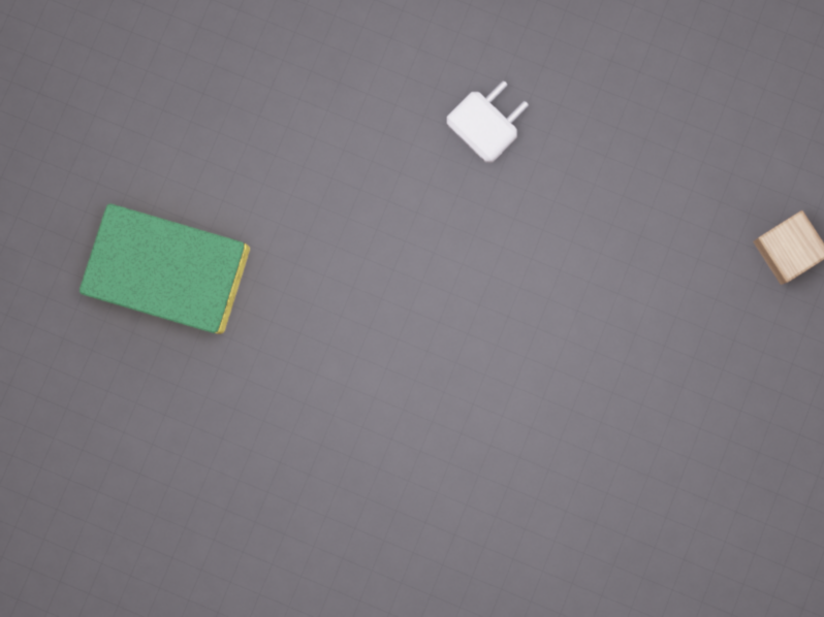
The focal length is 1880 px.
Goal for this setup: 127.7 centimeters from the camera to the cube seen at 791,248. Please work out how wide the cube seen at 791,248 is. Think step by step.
Distance: about 117.5 cm
Edges: (767, 263), (816, 232)
Size in pixels = sqrt((816 - 767)^2 + (263 - 232)^2) = 58 px
True size = distance * size in pixels / focal length = 117.5 * 58 / 1880 = 3.6 cm
